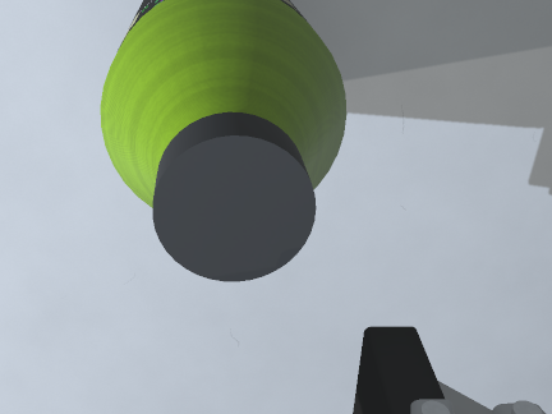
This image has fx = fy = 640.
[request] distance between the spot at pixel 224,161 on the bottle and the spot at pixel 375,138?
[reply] 195 mm
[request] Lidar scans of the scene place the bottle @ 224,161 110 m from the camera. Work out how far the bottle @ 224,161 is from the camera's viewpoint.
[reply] Roughly 113 mm. The 110 m figure must have the wrong number or unit.
